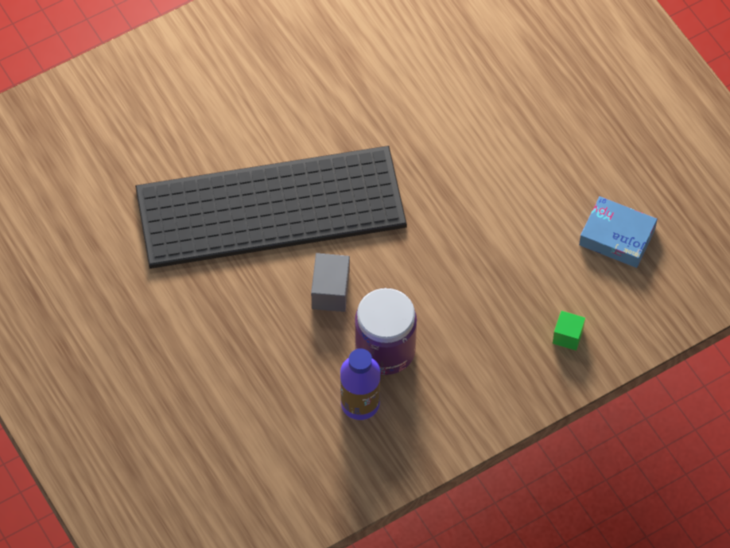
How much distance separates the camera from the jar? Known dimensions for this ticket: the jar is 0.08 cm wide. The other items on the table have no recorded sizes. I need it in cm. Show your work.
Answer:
0.08 cm can't be right, so I'll go by the picture.
Physical size ≈ 8.0 cm
Endpoints: (355, 331), (416, 331)
Size in the image = 416 - 355 = 61 px
Focal length ≈ 2660 px
Depth = focal length * physical size / size in the image = 2660 * 8.0 / 61 = 348.9 cm
